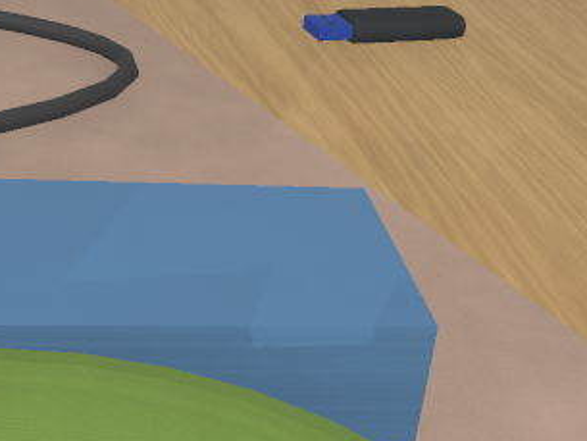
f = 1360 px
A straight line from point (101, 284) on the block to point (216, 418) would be 3 centimeters long.
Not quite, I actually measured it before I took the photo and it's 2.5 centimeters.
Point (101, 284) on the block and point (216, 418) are 2.5 centimeters apart.
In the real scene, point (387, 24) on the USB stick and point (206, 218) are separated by 18.9 centimeters, point to point.
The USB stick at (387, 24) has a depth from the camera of 36.5 centimeters.
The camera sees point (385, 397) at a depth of 17.3 centimeters.
